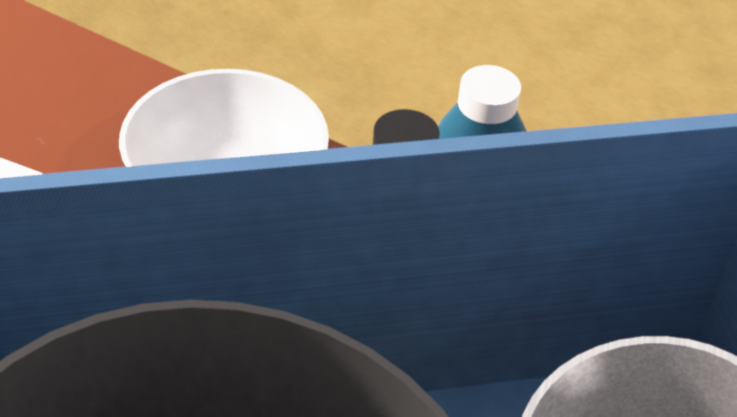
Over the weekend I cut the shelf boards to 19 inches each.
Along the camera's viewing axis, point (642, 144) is 21 inches out.
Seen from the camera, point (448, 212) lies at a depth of 21 inches.
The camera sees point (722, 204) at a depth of 22 inches.
